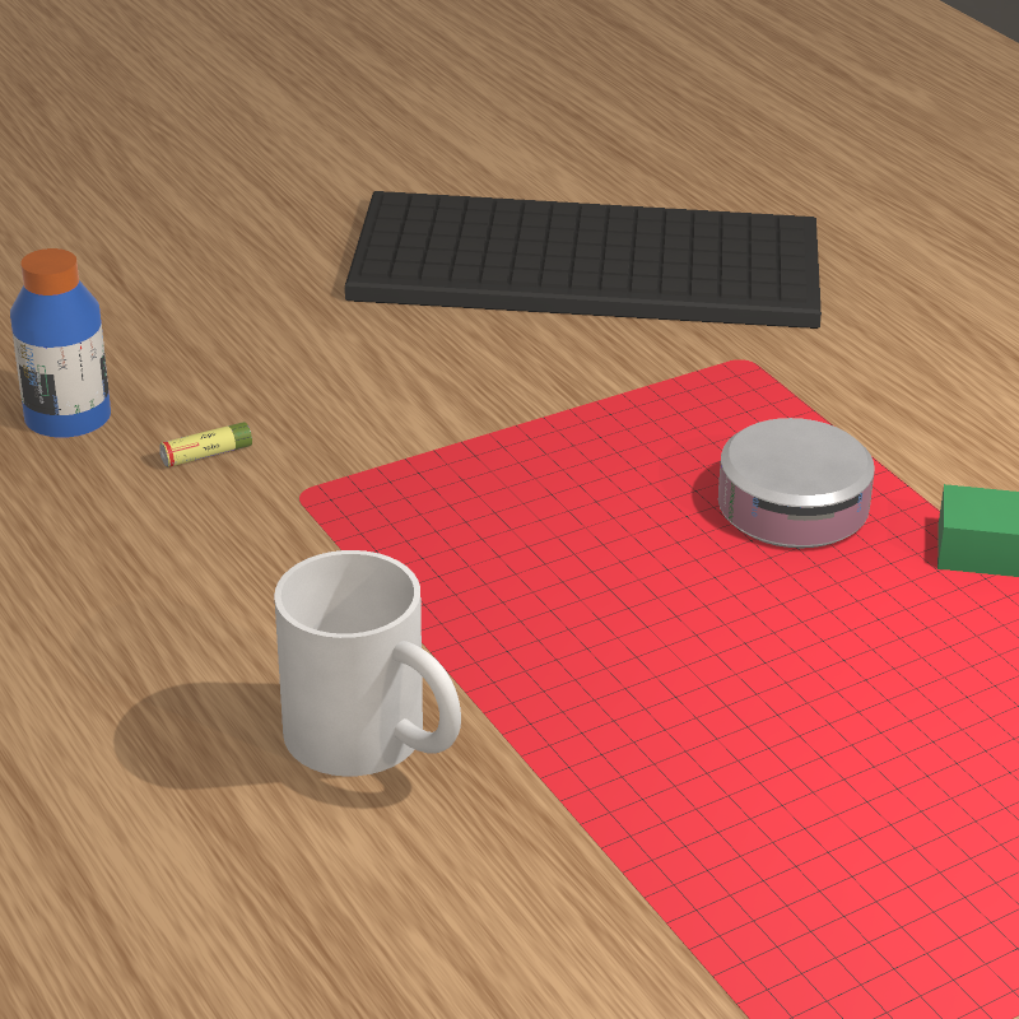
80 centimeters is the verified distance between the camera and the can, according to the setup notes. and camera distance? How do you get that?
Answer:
Distance from the camera ≈ 80.0 cm (given)
No estimate is needed, so the answer is 80.0 cm.
